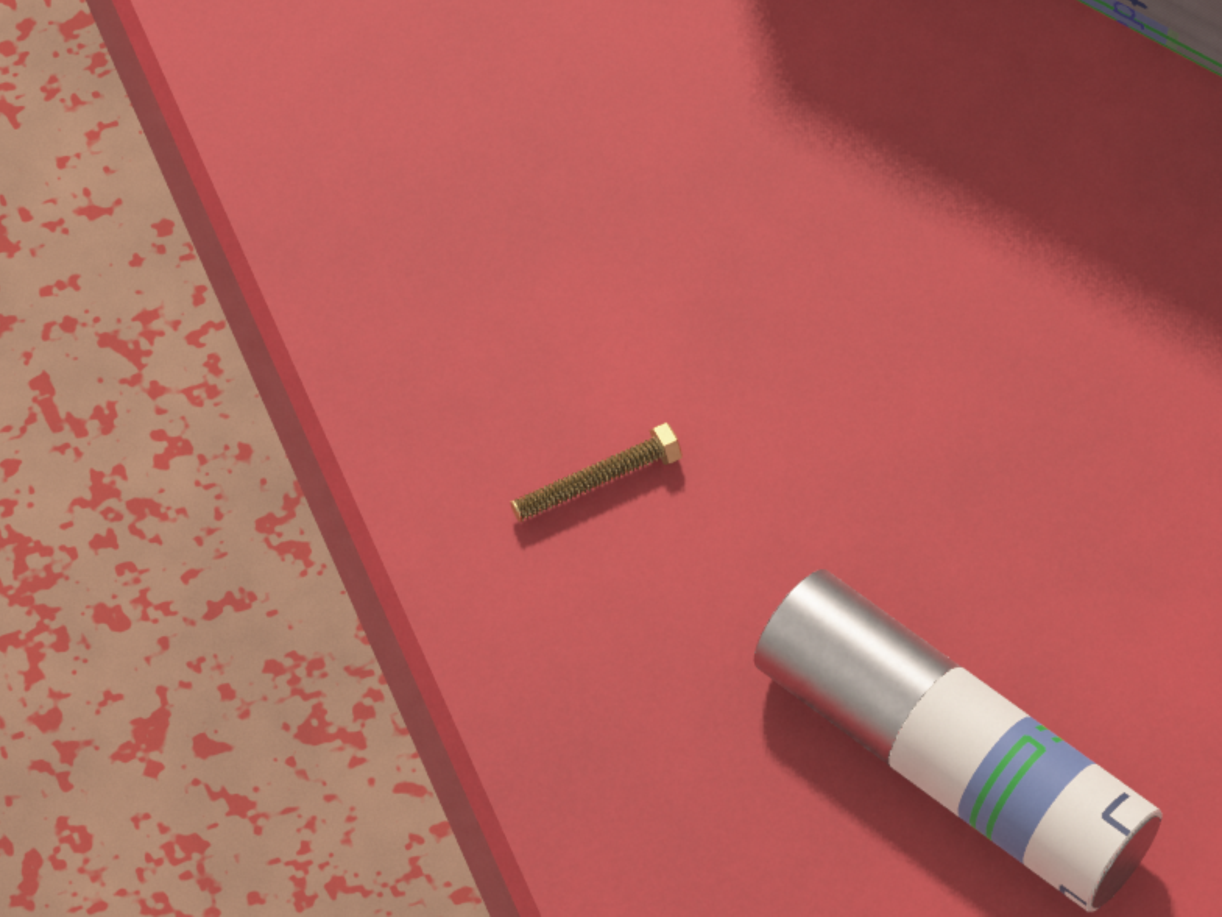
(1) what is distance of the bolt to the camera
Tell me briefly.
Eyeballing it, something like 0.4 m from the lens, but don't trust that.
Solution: Roughly 0.518 m from the viewpoint.
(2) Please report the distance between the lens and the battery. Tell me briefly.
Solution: 0.488 m or so.
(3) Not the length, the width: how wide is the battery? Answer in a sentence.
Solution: My estimate is 0.014 m.
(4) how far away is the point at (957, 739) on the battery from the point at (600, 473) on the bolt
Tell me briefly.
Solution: Straight line: 0.06 m.
